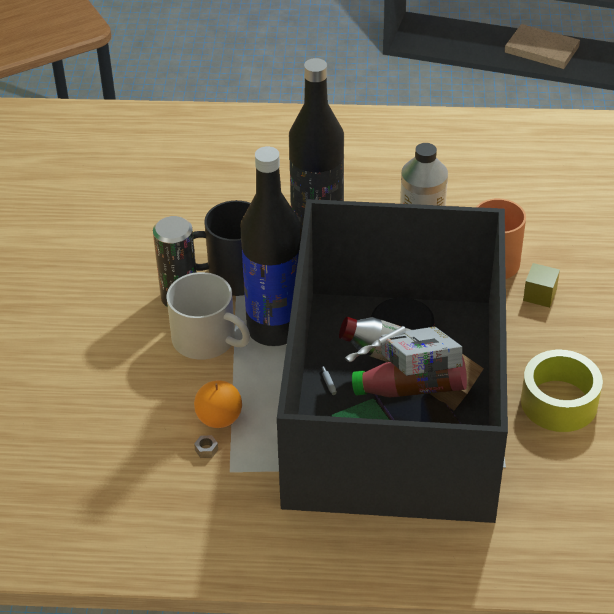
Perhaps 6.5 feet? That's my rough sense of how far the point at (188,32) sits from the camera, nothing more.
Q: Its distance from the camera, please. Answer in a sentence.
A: Relative to the camera, the point at (188,32) sits at a depth of 13.1 feet.
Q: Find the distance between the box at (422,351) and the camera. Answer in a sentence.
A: The z-distance from the camera to the box at (422,351) is 5.6 feet.
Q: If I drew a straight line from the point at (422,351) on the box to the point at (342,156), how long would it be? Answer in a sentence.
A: Taking depth into account, the point at (422,351) on the box and the point at (342,156) are 1.2 feet apart.
